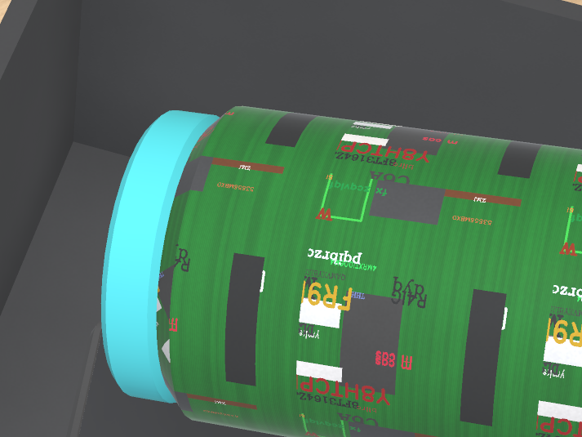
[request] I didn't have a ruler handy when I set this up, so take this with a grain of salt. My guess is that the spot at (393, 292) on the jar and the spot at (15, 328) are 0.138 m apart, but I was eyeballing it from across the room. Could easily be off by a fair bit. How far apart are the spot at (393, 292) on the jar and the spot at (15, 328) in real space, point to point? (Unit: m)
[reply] In the real scene, the spot at (393, 292) on the jar and the spot at (15, 328) are separated by 0.185 m, point to point.
